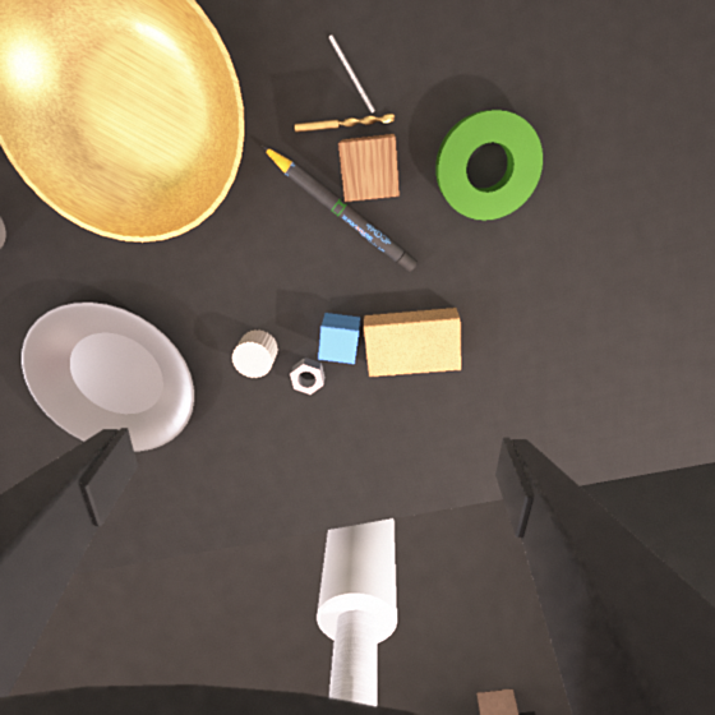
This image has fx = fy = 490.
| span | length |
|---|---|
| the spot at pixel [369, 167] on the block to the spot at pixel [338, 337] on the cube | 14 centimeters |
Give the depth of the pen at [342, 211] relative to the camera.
39 centimeters
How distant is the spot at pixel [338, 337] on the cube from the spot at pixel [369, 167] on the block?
14 centimeters
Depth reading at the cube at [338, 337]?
41.9 centimeters
